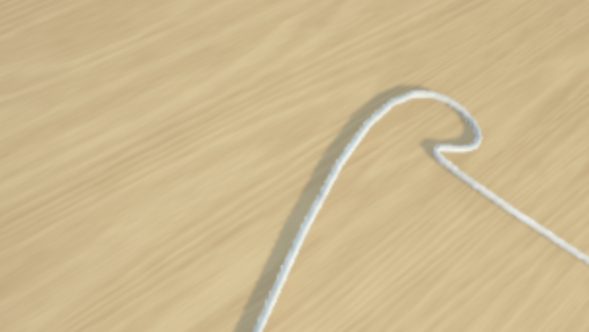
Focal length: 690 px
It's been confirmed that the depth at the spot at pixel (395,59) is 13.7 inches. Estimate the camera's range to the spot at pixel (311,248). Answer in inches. 11.4 inches
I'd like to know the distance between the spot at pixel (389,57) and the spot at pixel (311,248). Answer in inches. 4.4 inches
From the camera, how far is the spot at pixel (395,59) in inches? 13.7 inches
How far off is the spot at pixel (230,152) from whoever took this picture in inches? 11.3 inches
